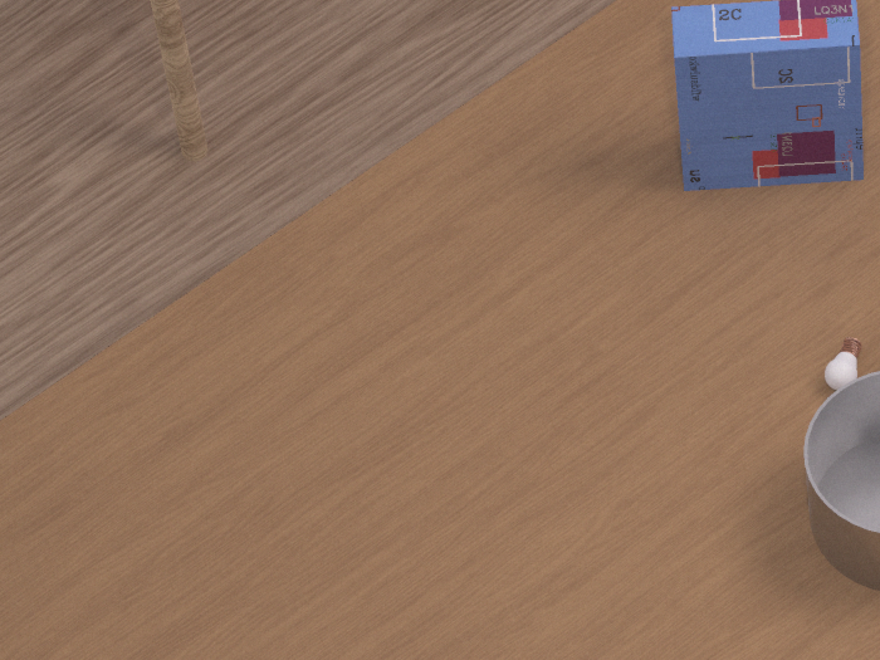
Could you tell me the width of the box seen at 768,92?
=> 16 cm
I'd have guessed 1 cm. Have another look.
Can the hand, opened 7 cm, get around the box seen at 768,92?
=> No
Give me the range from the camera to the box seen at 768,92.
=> Depth: 440 cm.
